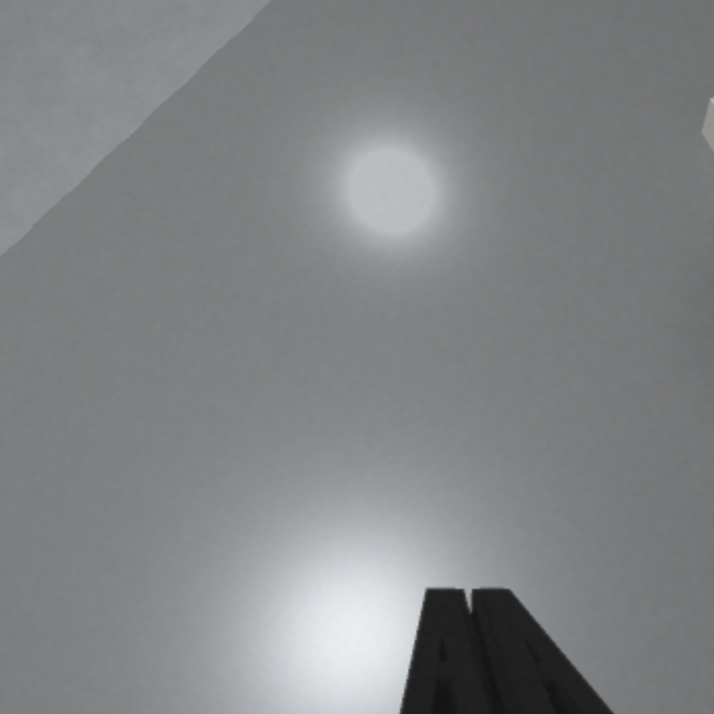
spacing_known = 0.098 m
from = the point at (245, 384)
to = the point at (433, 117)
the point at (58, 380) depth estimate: 0.259 m
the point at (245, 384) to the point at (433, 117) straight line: 0.098 m
